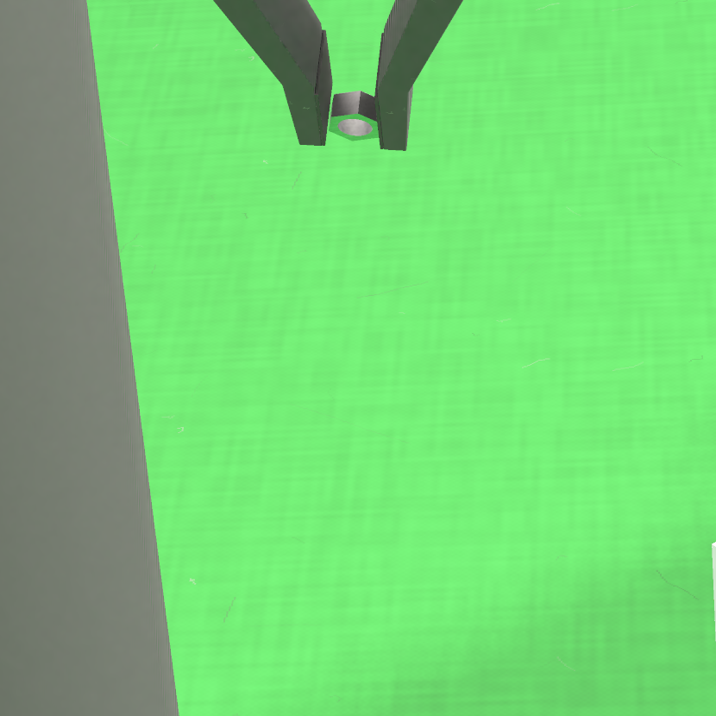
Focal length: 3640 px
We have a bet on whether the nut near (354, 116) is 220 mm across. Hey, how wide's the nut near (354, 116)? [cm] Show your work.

Depth ≈ 91.1 cm
Edges: (330, 118), (375, 113)
Apparent size = √((375 − 330)² + (118 − 113)²) = 45 px
True size = depth × apparent size ÷ focal length = 91.1 × 45 ÷ 3640 = 1.1 cm
